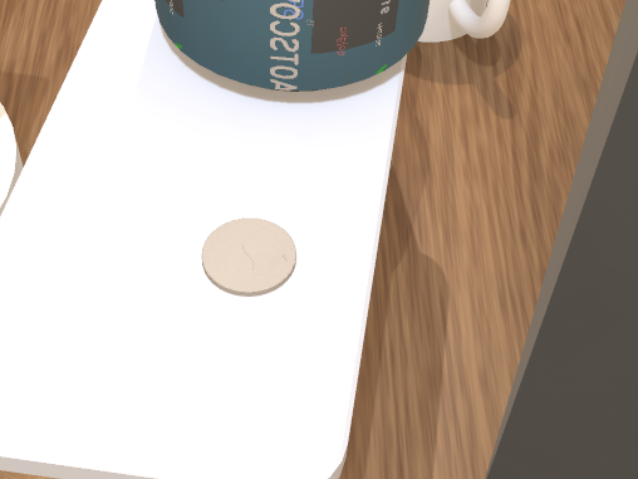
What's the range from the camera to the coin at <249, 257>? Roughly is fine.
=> 9 inches
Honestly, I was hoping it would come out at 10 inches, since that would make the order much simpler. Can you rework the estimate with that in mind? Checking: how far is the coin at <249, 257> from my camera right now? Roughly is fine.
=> 9 inches
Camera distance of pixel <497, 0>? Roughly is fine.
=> 18 inches
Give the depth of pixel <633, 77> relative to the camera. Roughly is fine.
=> 8 inches
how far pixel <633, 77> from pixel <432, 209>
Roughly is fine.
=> 10 inches
